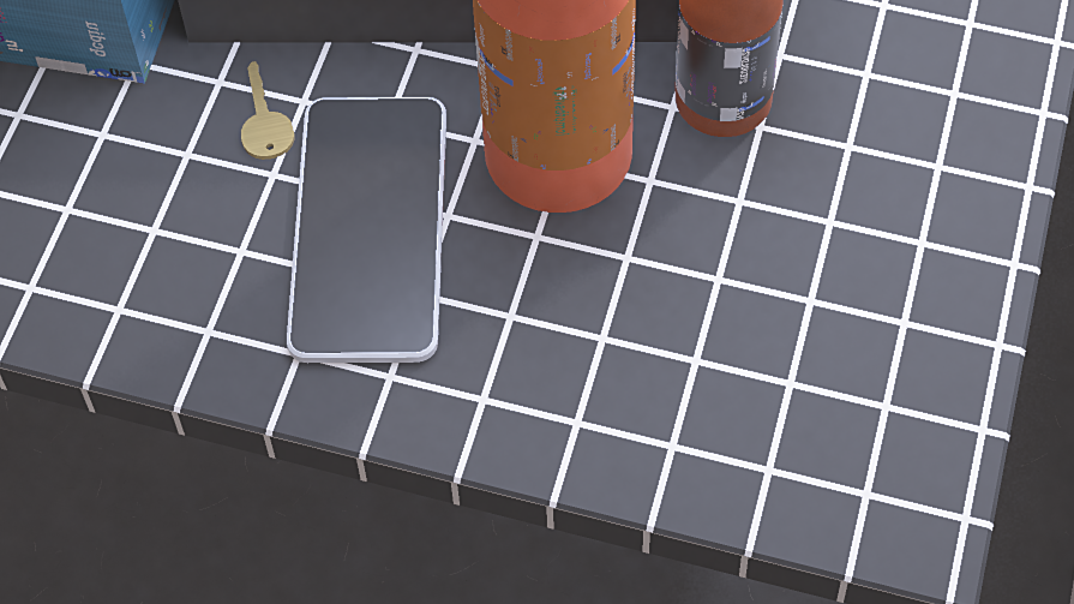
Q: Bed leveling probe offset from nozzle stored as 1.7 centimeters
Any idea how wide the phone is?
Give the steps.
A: Depth ≈ 114.7 cm
Edges: (296, 227), (442, 232)
Span in pixels = √((442 - 296)² + (232 - 227)²) = 146 px
Focal length ≈ 2310 px
Physical span = depth · span in pixels / focal length = 114.7 · 146 / 2310 = 7.2 cm
